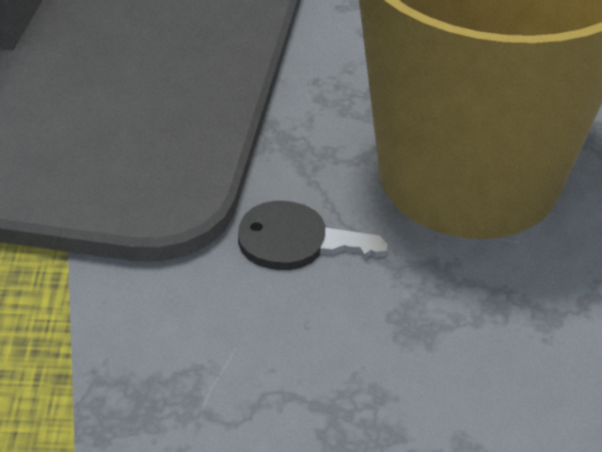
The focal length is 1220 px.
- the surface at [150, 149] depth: 38.6 centimetres
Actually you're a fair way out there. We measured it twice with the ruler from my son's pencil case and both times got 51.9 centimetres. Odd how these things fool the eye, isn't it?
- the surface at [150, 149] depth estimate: 51.9 centimetres
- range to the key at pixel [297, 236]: 49.5 centimetres
